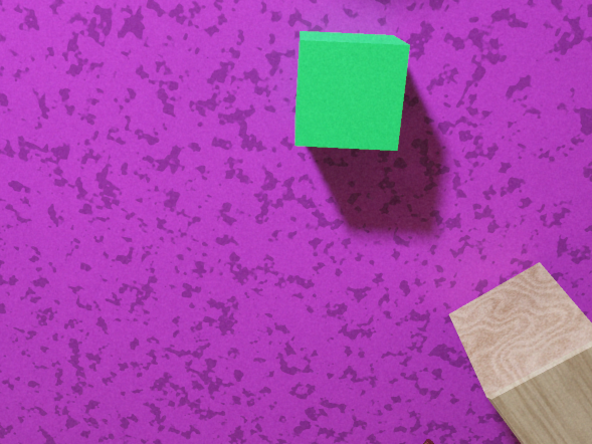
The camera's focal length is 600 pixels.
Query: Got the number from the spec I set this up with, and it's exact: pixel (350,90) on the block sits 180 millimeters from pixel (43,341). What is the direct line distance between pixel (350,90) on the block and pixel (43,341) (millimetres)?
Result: 180 millimeters
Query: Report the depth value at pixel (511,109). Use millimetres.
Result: 230 millimeters
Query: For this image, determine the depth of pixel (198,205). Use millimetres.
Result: 245 millimeters
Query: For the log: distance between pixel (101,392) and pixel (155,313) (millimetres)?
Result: 51 millimeters
